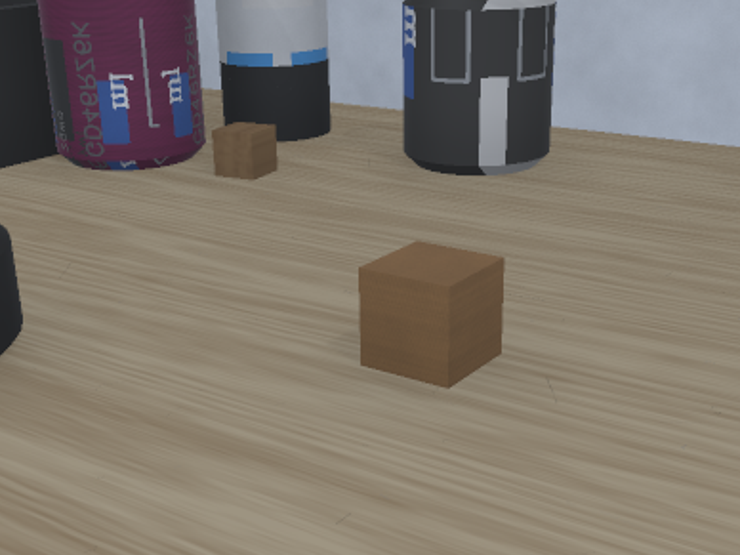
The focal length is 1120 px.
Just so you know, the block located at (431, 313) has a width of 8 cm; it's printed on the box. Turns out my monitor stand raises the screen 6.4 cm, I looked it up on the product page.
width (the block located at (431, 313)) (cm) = 8
